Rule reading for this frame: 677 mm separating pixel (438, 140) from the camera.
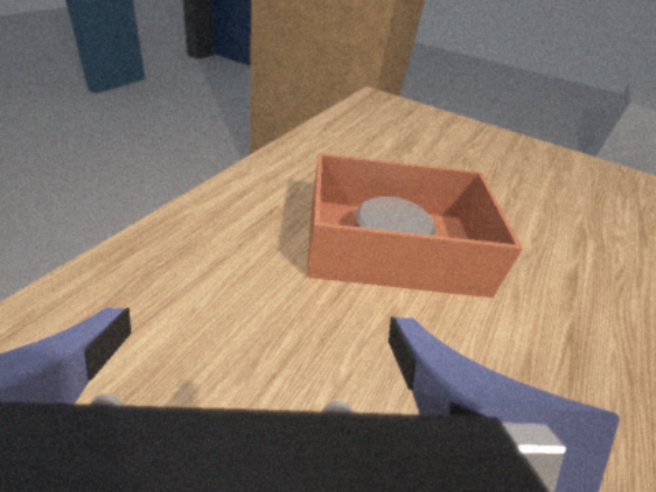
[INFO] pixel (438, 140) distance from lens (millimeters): 677
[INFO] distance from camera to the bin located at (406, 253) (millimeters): 375
